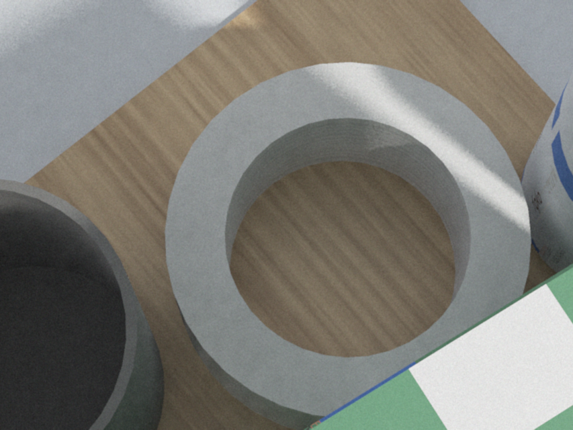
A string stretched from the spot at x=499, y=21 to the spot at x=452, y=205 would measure 8.3 cm.
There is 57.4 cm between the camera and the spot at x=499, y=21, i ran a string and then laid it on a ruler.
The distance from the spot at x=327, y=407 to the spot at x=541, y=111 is 14.1 cm.
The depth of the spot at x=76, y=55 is 57.1 cm.
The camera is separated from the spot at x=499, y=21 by 57.4 cm.
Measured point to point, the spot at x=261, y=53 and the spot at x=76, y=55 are 6.5 cm apart.
